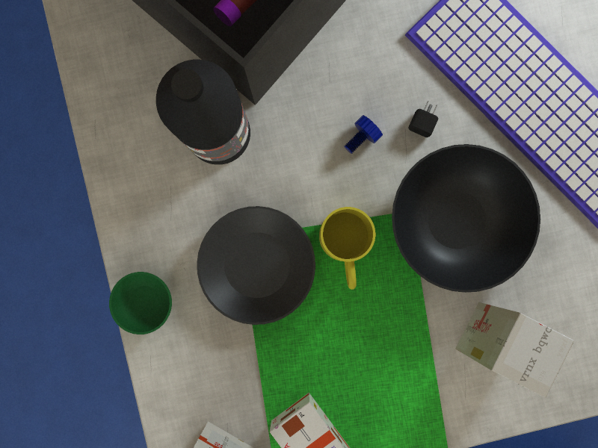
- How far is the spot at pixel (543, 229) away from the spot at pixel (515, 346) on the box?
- 0.265 metres.
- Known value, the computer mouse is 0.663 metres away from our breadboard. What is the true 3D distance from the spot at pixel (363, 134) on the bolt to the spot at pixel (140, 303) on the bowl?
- 0.378 metres.
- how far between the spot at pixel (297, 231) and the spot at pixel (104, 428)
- 1.103 metres.
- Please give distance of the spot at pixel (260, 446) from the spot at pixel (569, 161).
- 0.565 metres.
